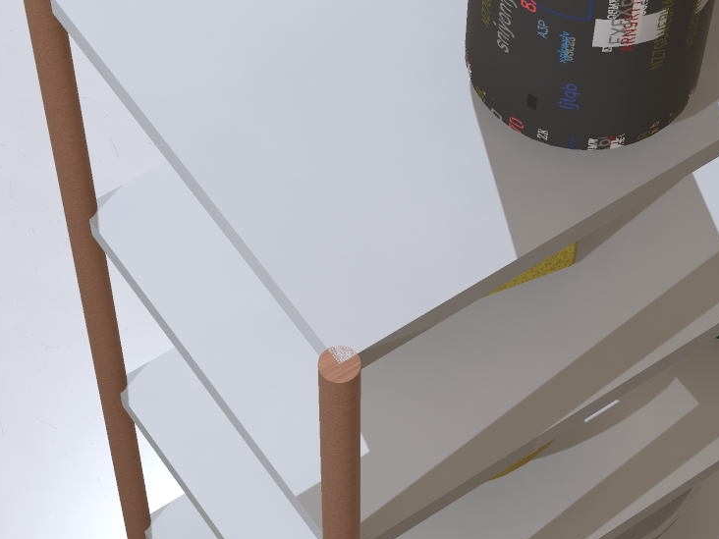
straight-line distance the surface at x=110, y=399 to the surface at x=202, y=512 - 6.9 centimeters.
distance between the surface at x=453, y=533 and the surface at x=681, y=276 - 16.6 centimeters.
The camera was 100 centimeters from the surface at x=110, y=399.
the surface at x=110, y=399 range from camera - 100 centimeters.
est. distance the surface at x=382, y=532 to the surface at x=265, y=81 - 17.2 centimeters.
